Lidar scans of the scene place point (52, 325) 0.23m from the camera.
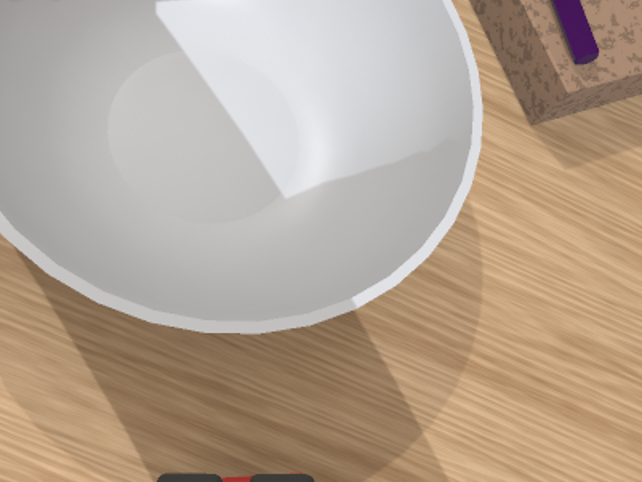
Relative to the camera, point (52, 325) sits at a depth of 0.23m.
